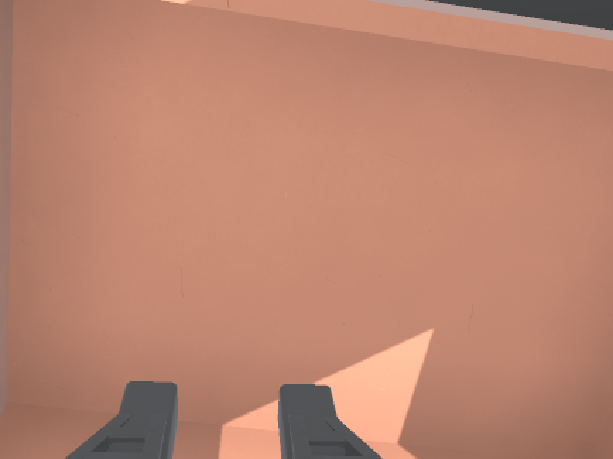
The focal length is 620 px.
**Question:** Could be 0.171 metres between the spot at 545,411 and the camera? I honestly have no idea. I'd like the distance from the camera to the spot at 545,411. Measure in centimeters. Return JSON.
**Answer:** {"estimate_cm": 22.2}

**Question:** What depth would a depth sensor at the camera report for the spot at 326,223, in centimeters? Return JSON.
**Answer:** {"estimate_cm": 18.4}

